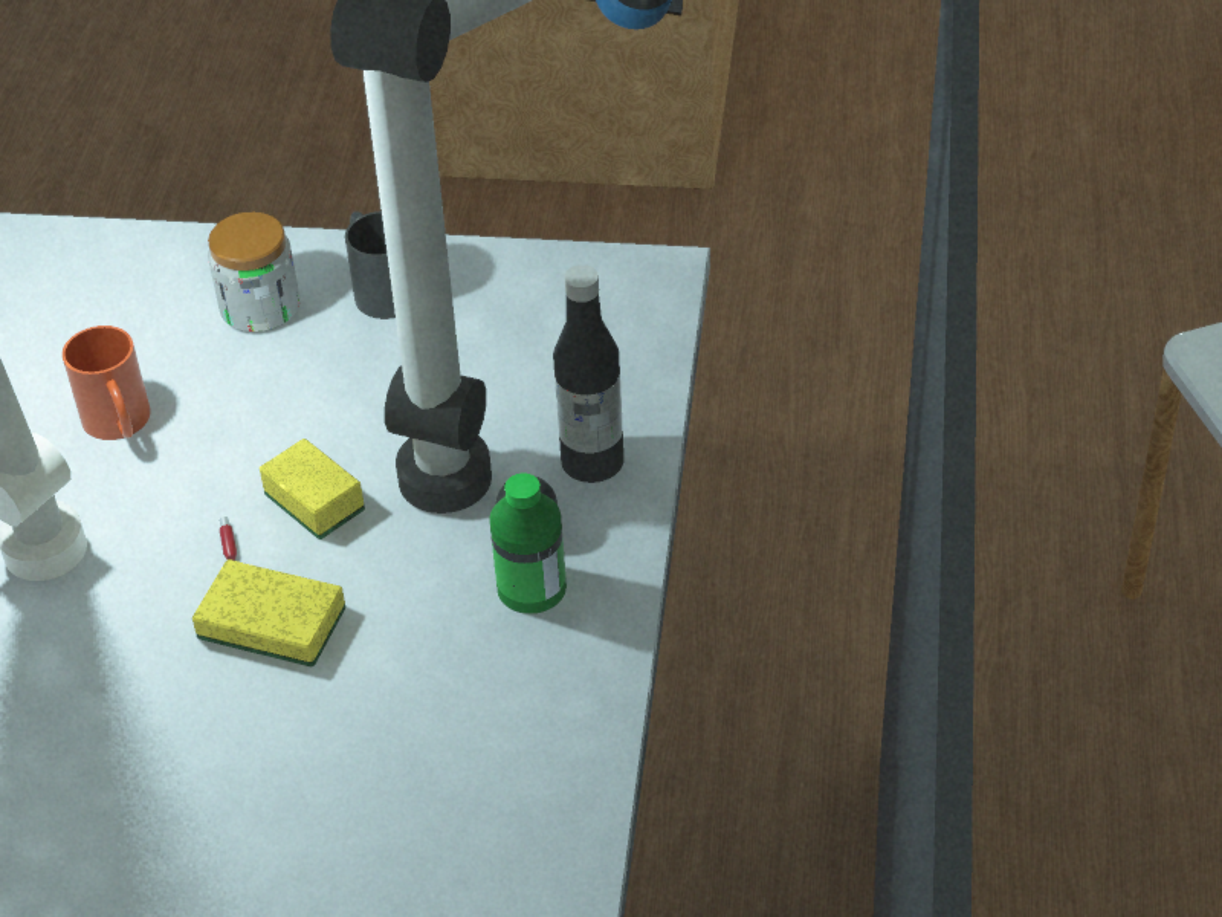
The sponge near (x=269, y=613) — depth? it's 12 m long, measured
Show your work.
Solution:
12 m can't be right, so I'll go by the picture.
True span ≈ 11.9 cm
Edges: (205, 596), (333, 628)
Span in the image = √((333 - 205)² + (628 - 596)²) = 132 px
Focal length ≈ 2260 px
Depth = focal length × true span / span in the image = 2260 × 11.9 / 132 = 203.7 cm
